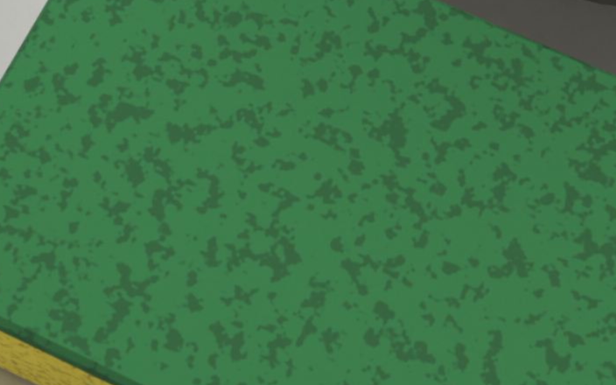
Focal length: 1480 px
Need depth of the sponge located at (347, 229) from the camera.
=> Approximately 20.6 centimetres.
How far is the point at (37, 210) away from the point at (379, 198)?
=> Straight line: 4.8 centimetres.
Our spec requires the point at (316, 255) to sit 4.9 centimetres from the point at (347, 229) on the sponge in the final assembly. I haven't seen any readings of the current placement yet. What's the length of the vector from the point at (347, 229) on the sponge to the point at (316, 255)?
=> I get 0.6 centimetres.
